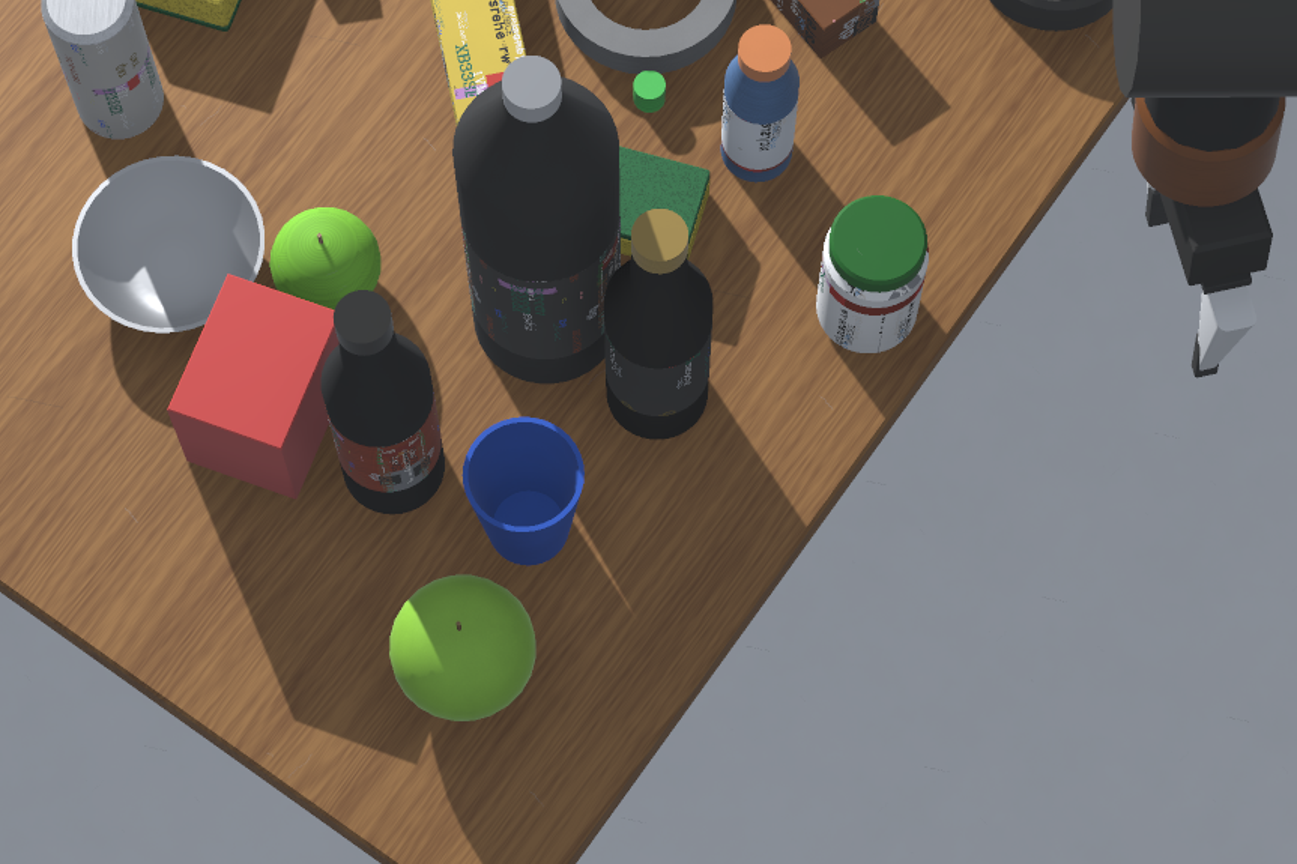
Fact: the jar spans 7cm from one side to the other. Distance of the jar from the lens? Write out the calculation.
Physical span ≈ 7.0 cm, as given
Opposite edges: (821, 266), (923, 281)
Apparent span = √((923 − 821)² + (281 − 266)²) = 103 px
Focal length ≈ 3220 px
Distance from the camera = focal length × physical span / apparent span = 3220 × 7.0 / 103 = 218.8 cm
